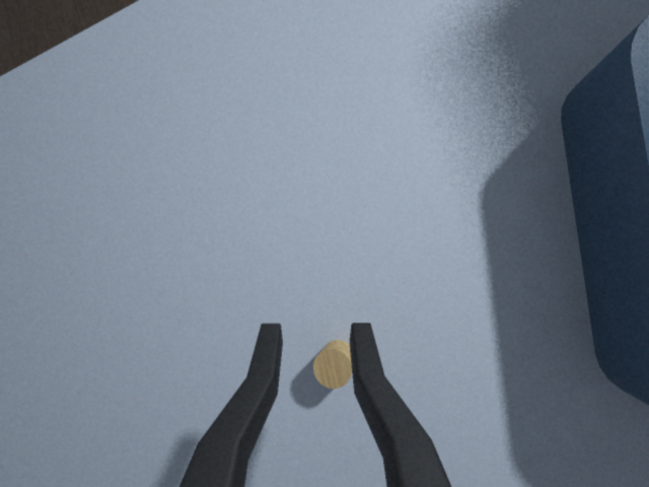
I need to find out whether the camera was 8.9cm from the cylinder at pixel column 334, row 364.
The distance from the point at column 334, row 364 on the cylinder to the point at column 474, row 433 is 10.3cm.
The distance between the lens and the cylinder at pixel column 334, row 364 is 20cm.
